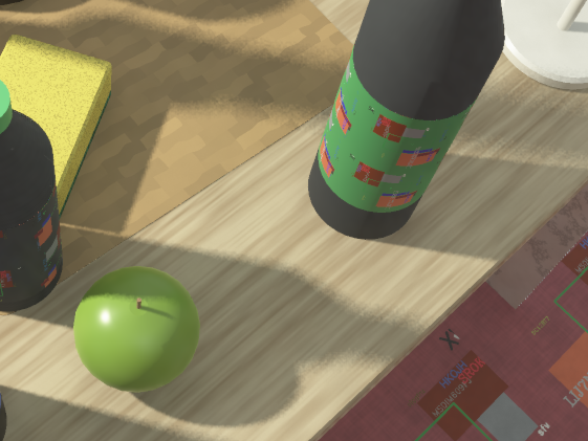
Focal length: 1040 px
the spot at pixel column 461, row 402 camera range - 1427 millimeters
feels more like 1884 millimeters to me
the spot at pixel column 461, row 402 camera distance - 1427 millimeters
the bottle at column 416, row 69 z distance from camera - 534 millimeters
